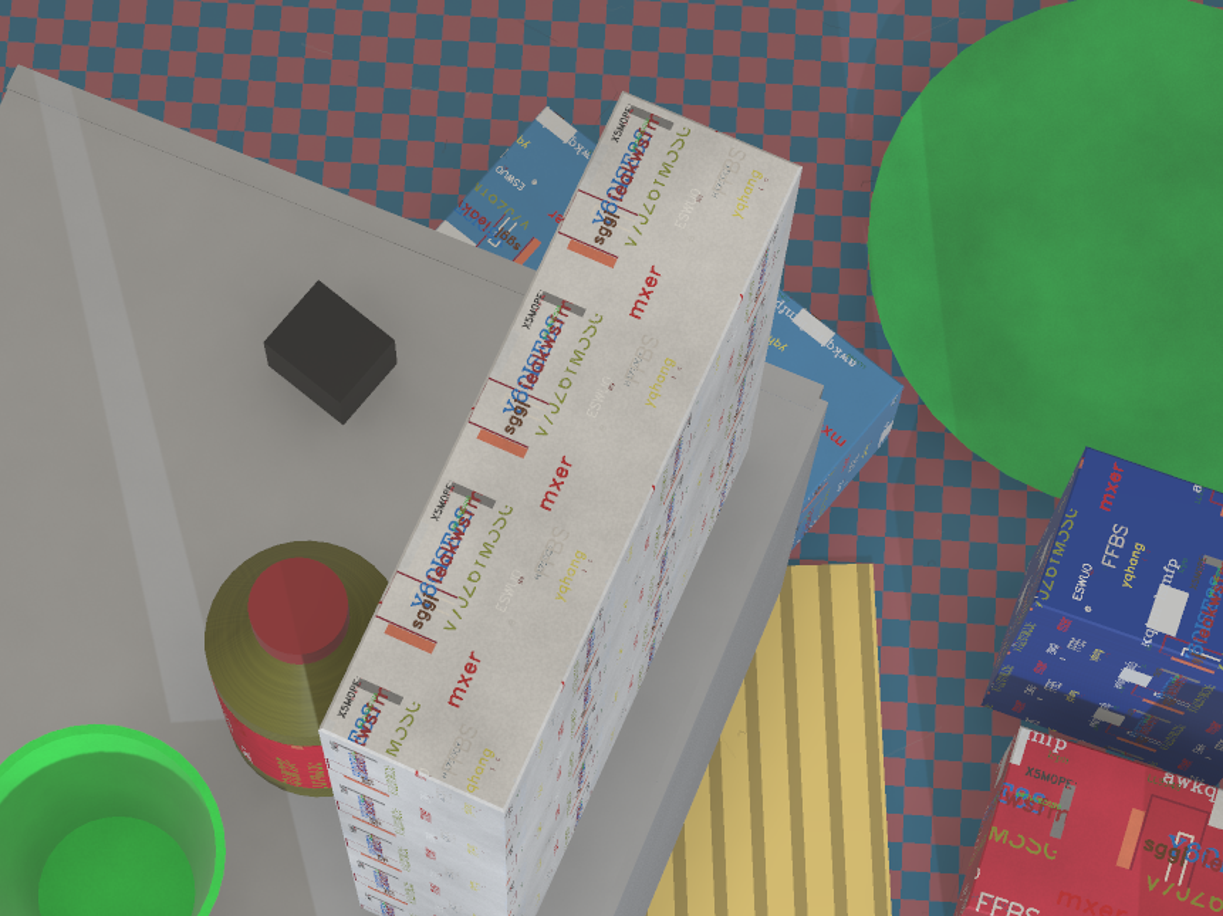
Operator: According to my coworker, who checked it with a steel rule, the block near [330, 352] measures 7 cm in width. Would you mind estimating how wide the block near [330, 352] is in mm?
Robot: 70 mm
